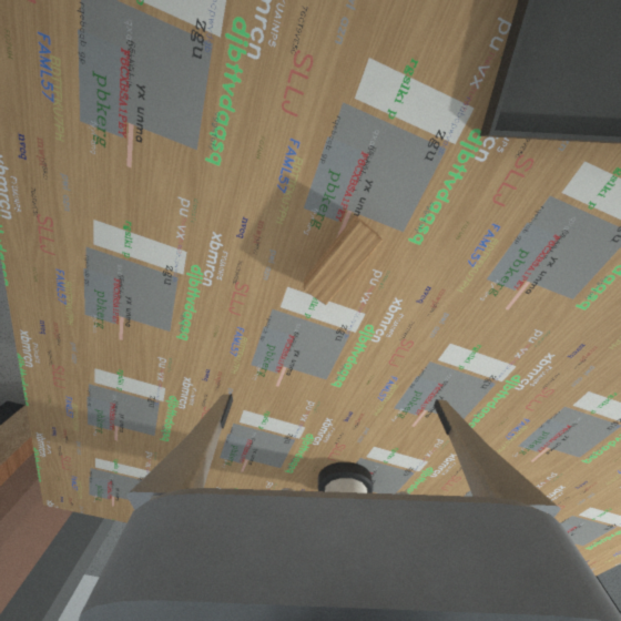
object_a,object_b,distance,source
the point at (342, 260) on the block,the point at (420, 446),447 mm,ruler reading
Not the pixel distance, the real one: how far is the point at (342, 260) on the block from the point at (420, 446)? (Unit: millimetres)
447 mm
